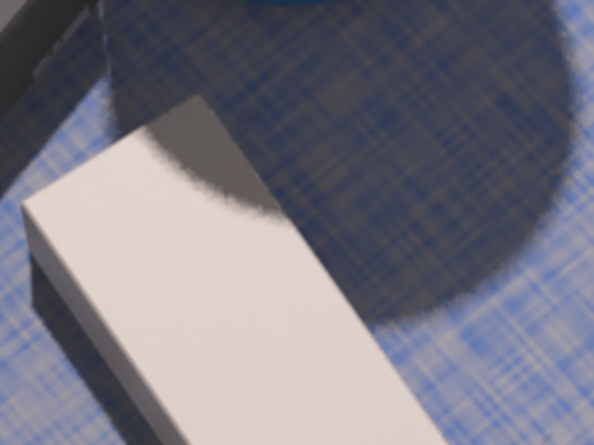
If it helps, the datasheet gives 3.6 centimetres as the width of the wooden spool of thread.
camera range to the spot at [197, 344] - 82.2 centimetres
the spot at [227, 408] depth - 81.8 centimetres
